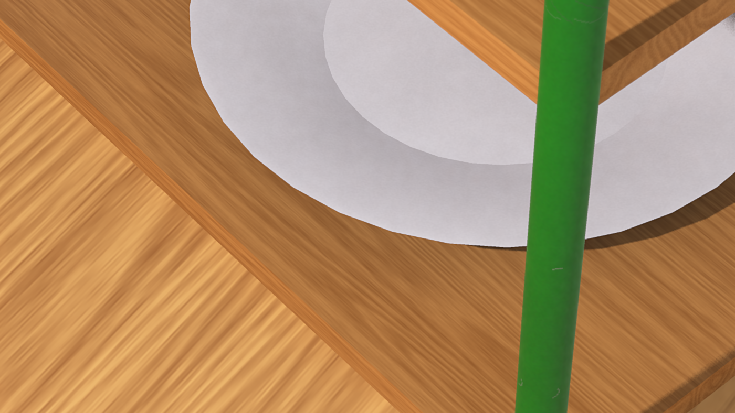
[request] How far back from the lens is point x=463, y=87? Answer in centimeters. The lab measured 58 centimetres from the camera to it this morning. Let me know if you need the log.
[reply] 58 centimetres
